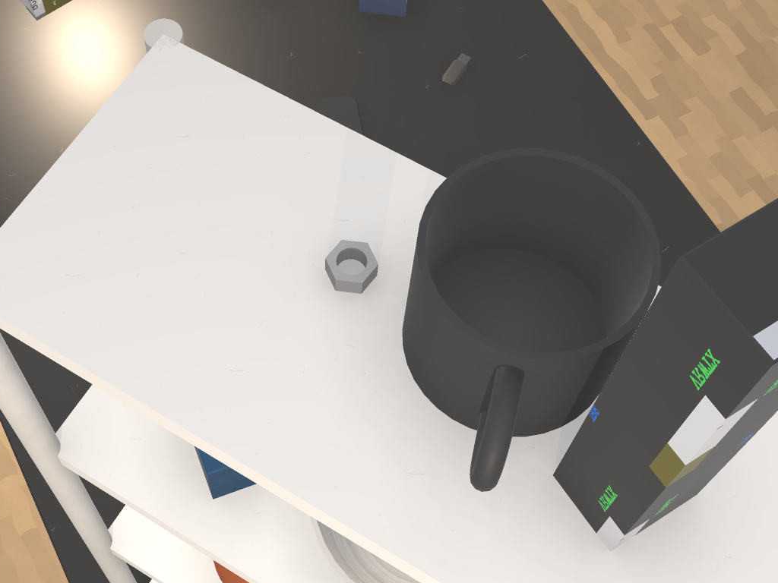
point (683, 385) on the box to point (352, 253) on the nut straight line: 19 centimetres
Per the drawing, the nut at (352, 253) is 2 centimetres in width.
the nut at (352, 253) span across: 2 centimetres
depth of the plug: 123 centimetres
